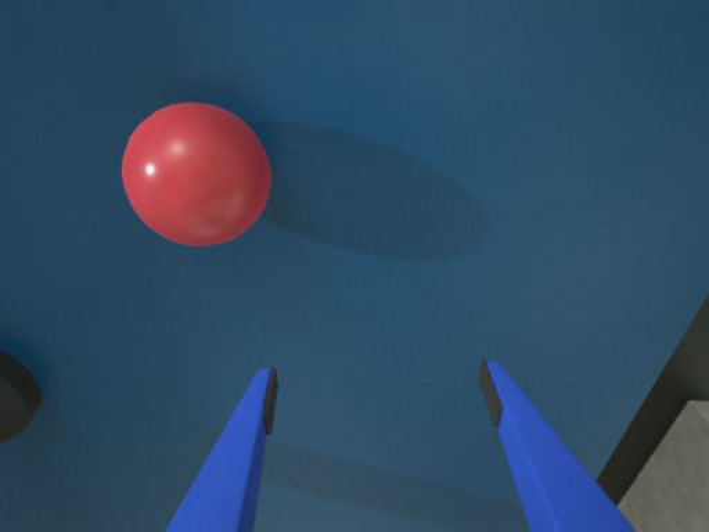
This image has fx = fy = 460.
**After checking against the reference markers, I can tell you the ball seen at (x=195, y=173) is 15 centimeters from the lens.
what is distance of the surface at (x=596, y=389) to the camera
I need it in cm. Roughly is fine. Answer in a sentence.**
The surface at (x=596, y=389) has a depth from the camera of 29 centimeters.

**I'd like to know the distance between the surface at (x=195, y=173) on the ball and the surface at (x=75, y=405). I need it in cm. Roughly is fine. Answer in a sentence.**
Between the surface at (x=195, y=173) on the ball and the surface at (x=75, y=405), the distance is 20 centimeters.

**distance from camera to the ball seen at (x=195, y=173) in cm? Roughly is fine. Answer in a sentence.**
The camera sees the ball seen at (x=195, y=173) at a depth of 15 centimeters.

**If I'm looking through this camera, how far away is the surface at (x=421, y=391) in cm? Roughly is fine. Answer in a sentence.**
The surface at (x=421, y=391) sits 28 centimeters from the camera.

